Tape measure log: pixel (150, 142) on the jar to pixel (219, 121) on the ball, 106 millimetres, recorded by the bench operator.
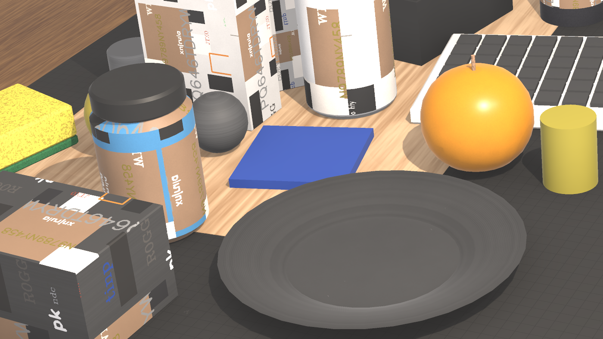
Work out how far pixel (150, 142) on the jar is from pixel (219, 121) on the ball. No need to estimate: it's 106 millimetres.
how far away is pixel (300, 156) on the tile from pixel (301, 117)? Straight line: 63 millimetres.
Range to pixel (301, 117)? 970 millimetres.
